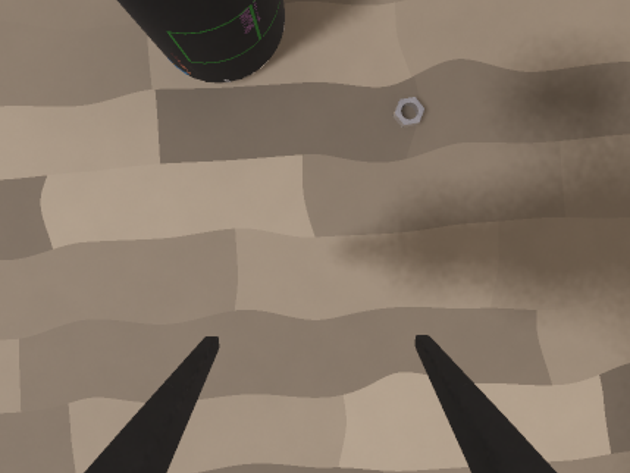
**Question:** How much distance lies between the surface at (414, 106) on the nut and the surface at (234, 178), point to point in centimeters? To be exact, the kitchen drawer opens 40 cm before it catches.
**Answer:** 9.8 centimetres

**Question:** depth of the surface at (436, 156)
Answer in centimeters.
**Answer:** 24.6 centimetres

